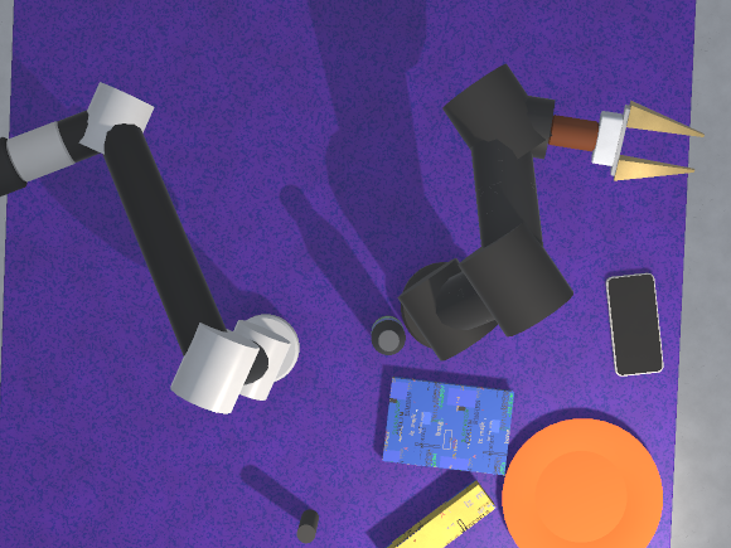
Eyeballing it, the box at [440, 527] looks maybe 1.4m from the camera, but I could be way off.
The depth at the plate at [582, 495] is 1.57m.
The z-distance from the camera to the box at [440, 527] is 1.54m.
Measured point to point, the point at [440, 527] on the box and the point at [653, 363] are 0.42m apart.
